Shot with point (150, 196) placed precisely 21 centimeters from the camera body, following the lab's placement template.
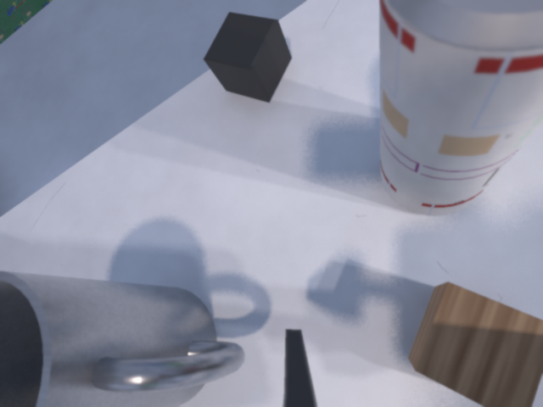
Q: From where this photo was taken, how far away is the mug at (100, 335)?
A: 10.4 centimeters.
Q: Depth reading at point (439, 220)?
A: 15.6 centimeters.
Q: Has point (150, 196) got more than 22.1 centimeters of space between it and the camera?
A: Nope.
